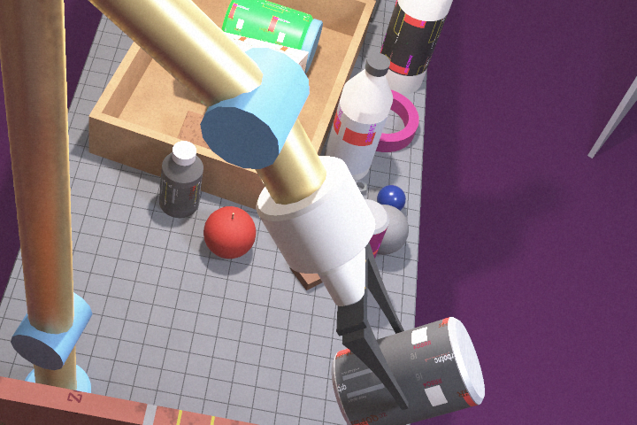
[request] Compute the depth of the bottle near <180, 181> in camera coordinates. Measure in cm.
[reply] 125.4 cm
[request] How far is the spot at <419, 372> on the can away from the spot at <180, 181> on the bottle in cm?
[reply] 54.9 cm
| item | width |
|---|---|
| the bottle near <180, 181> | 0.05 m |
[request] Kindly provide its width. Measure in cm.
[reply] 5 cm
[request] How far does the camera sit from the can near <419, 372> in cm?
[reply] 76.9 cm
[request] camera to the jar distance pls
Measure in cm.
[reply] 140.9 cm
